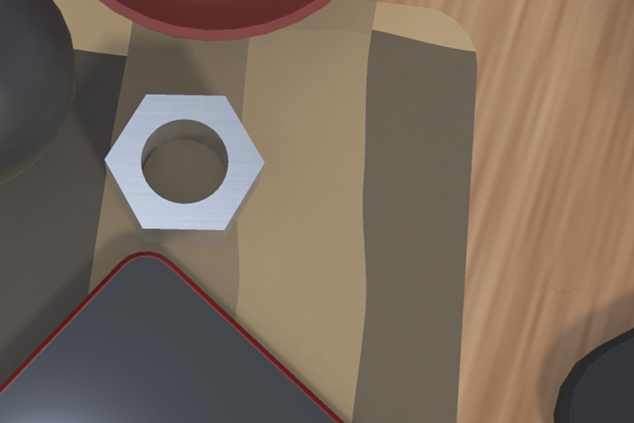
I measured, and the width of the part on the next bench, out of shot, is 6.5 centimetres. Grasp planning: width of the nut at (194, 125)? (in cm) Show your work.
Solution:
Depth ≈ 37.5 cm
Endpoints: (105, 168), (261, 171)
Span in the image = √((261 - 105)² + (171 - 168)²) = 156 px
Focal length ≈ 1350 px
True span = depth × span in the image / focal length = 37.5 × 156 / 1350 = 4.3 cm
